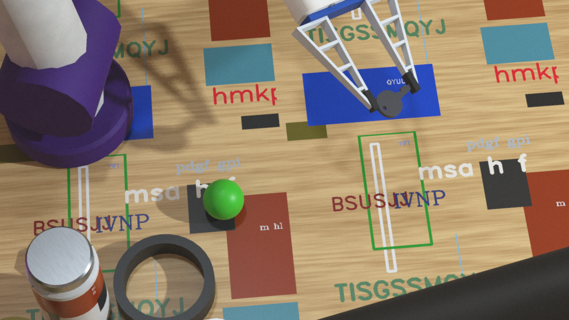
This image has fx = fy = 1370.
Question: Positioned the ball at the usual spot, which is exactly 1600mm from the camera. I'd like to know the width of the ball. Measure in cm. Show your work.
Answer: Distance from the camera = 160.0 cm (given)
Edge pixels: (203, 199), (243, 199)
Size in the image = 243 − 203 = 40 px
Real size = distance from the camera × size in the image / focal length = 160.0 × 40 / 1370 = 4.7 cm
